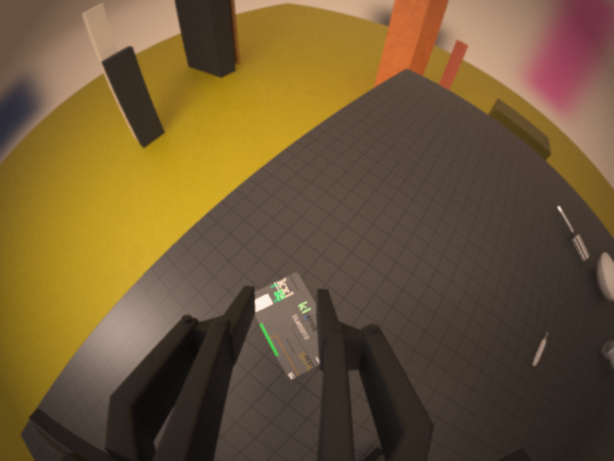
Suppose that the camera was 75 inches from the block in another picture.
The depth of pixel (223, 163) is 55 inches.
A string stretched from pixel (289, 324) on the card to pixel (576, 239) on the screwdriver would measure 20.2 inches.
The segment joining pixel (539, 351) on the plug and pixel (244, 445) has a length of 13.6 inches.
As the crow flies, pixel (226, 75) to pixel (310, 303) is 95.3 inches.
